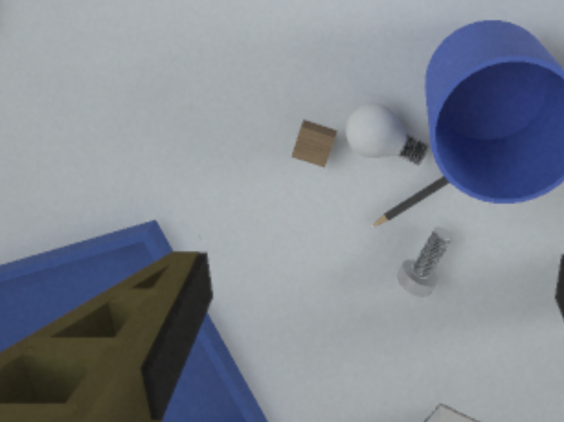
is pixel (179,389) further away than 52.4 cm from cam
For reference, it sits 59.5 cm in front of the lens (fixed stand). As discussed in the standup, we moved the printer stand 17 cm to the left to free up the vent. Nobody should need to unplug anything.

yes

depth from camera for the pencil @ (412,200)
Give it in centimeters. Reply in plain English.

45.1 cm.

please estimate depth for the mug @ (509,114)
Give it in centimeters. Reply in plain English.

40.5 cm.

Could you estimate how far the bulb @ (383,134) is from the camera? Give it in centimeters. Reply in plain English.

Depth: 39.8 cm.

